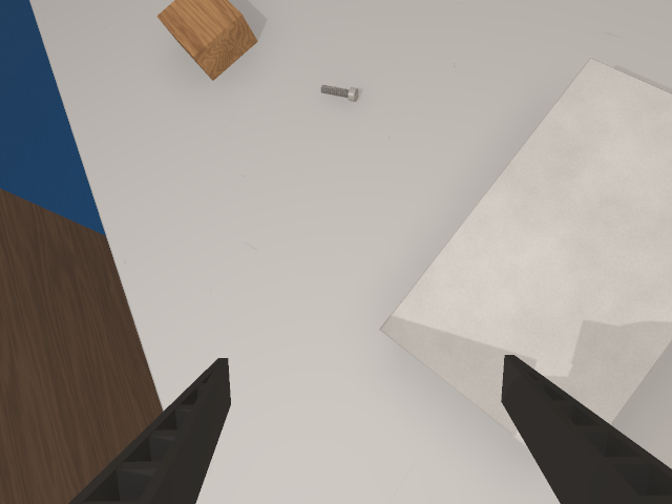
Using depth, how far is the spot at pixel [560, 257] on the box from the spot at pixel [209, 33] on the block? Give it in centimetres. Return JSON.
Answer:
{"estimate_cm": 28.9}
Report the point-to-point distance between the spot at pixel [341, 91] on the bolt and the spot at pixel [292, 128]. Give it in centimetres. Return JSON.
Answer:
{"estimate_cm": 4.4}
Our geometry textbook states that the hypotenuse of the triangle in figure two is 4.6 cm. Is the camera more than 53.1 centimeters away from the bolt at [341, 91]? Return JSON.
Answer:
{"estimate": false}
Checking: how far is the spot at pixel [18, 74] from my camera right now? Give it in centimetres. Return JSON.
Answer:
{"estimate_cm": 153.2}
